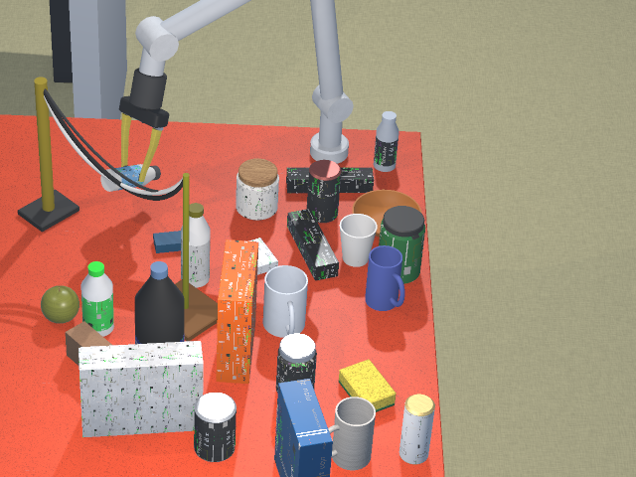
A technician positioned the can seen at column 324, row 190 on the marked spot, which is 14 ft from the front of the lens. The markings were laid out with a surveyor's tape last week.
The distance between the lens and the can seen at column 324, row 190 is 14 ft.
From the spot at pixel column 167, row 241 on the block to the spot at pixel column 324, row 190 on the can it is 1.3 ft.
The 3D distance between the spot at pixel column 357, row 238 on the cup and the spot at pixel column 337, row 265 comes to 0.3 ft.
